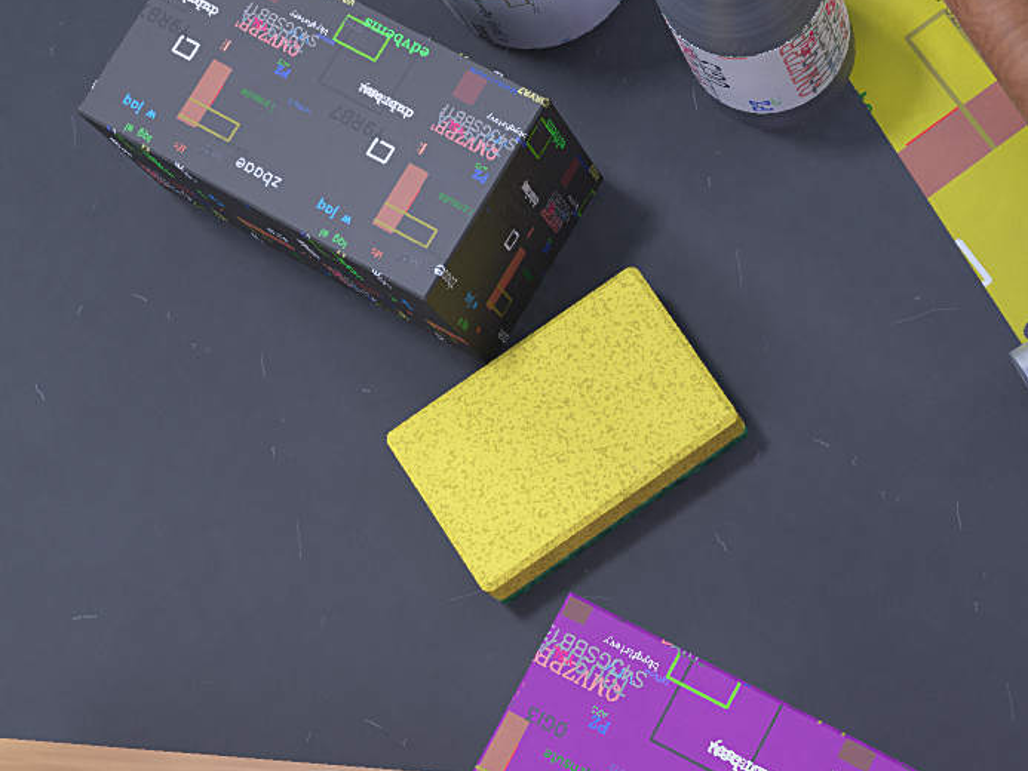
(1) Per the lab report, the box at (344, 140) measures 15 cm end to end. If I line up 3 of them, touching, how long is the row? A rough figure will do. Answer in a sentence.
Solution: It works out to 45 cm.
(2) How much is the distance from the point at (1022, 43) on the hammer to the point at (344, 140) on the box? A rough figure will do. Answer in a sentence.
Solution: Measured in 3D, the distance from the point at (1022, 43) on the hammer to the point at (344, 140) on the box is 21 cm.
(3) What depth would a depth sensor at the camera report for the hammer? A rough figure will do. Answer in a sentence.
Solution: The hammer is at a depth of 95 cm.
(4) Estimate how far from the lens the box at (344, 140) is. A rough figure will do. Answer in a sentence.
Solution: Along the camera's viewing axis, the box at (344, 140) is 91 cm out.
